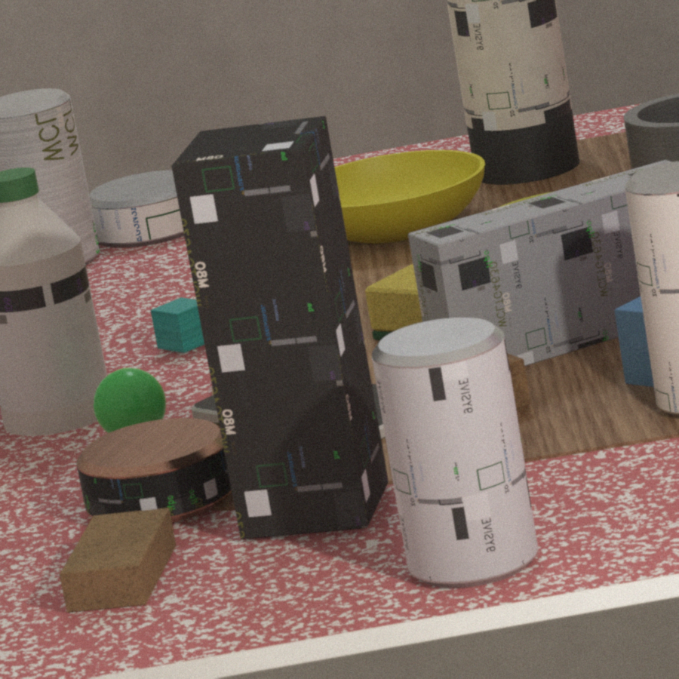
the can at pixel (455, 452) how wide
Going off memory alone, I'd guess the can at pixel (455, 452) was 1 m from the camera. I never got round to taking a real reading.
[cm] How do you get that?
Distance from the camera ~ 167.2 cm
Edge pixels: (390, 463), (520, 442)
Size in pixels = sqrt((520 - 390)**2 + (463 - 442)**2) = 132 px
Focal length ~ 3390 px
Real size = distance from the camera * size in pixels / focal length = 167.2 * 132 / 3390 = 6.5 cm
